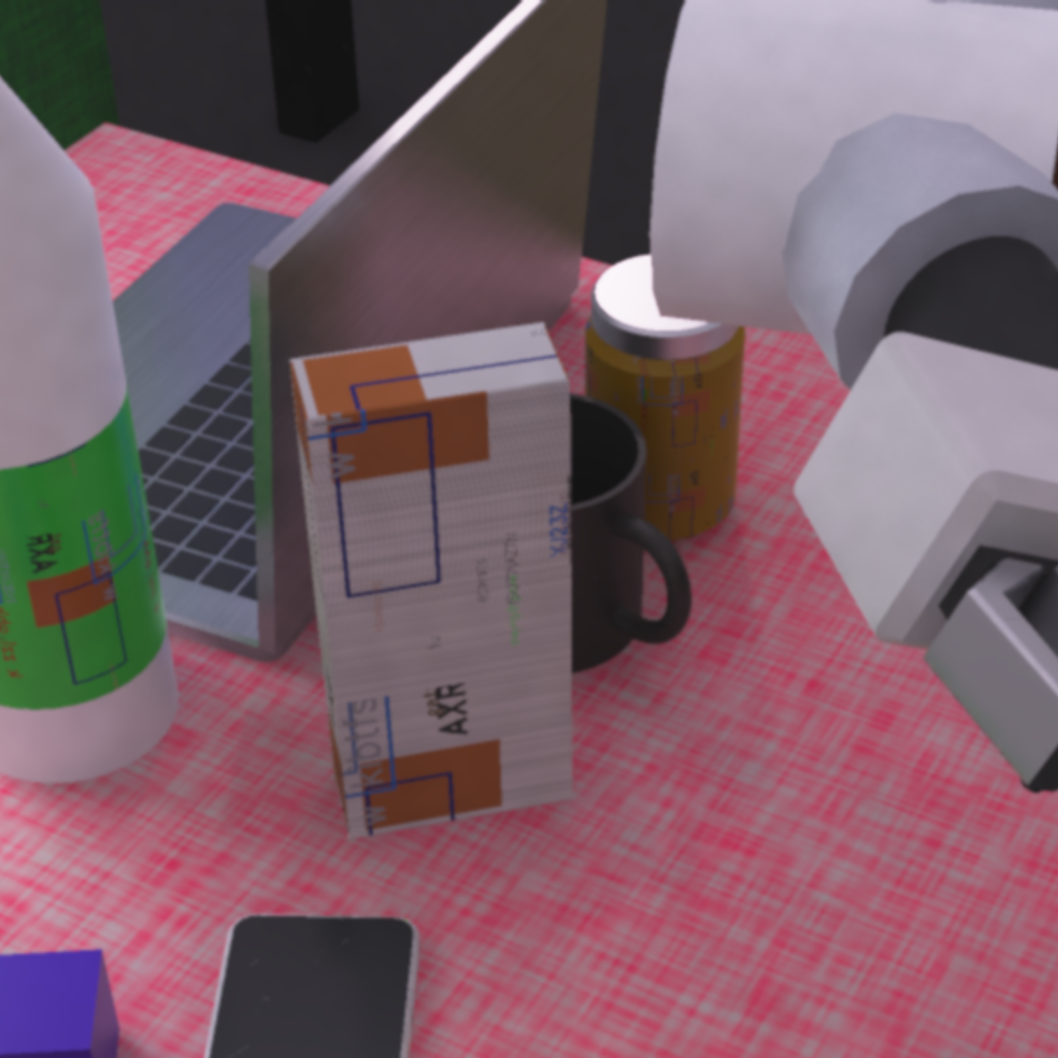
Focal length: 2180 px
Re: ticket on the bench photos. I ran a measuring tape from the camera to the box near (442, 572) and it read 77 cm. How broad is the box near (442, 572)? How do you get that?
Distance ~ 77.0 cm (given)
Opposite edges: (316, 595), (571, 567)
Size in the image = sqrt((571 - 316)**2 + (595 - 567)**2) = 257 px
Physical size = distance * size in the image / focal length = 77.0 * 257 / 2180 = 9.1 cm
